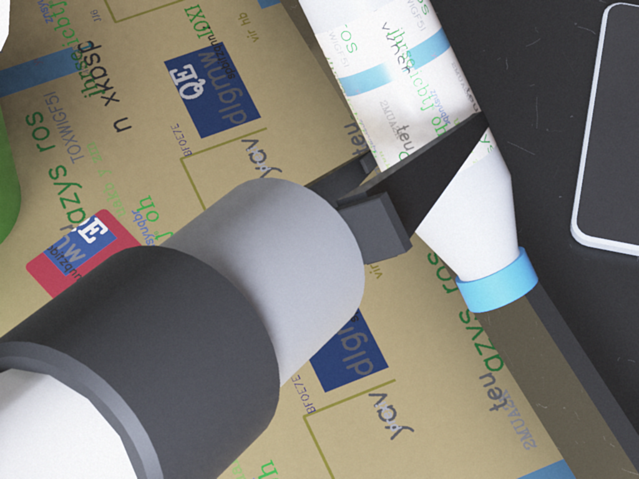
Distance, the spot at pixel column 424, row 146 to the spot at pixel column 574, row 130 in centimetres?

33

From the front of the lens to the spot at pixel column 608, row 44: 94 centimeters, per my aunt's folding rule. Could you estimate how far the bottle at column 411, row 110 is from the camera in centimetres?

63

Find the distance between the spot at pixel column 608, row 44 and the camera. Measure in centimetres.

94

